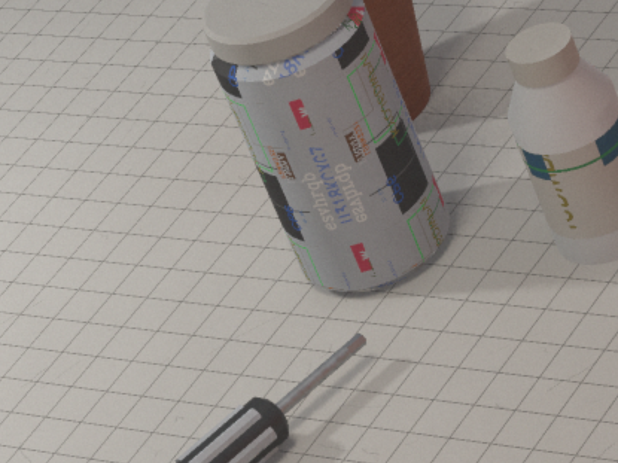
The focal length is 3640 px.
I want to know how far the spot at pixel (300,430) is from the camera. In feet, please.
5.2

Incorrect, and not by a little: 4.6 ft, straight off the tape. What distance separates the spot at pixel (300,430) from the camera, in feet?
4.6

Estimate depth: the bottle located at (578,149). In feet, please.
4.6

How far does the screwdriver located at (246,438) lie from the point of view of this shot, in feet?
4.5

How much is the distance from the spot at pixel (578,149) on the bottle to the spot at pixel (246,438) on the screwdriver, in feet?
0.6

